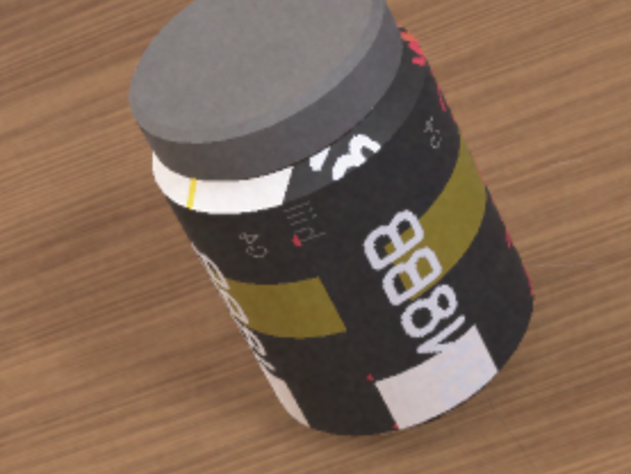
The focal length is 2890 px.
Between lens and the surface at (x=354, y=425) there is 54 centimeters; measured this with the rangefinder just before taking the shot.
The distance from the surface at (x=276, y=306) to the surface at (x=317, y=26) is 5 centimeters.
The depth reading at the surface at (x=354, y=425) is 54 centimeters.
